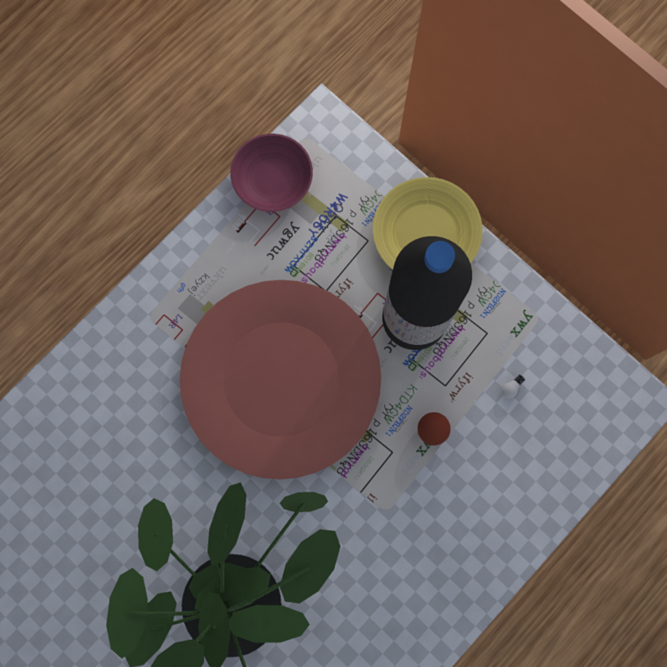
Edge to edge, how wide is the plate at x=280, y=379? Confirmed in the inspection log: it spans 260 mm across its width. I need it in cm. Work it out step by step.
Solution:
Actual size: about 26.0 cm (given)
No estimate is needed, so the answer is 26.0 cm.
